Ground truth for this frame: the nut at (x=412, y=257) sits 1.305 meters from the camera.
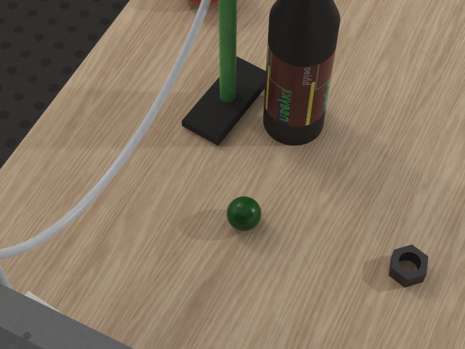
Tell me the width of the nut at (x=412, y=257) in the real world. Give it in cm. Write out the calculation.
Distance = 130.5 cm (from the question)
Opposite edges: (390, 263), (426, 268)
Apparent span = √((426 − 390)² + (268 − 263)²) = 36 px
Focal length ≈ 850 px
Real span = distance × apparent span / focal length = 130.5 × 36 / 850 = 5.5 cm
